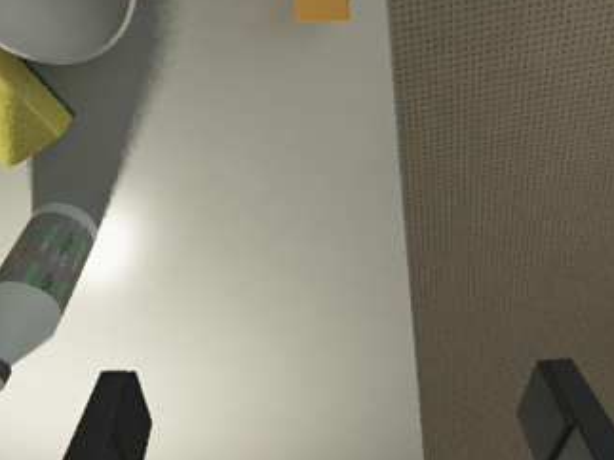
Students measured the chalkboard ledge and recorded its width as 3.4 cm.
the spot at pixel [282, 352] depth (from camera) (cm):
65.1
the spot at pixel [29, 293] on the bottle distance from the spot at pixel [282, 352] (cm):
31.9
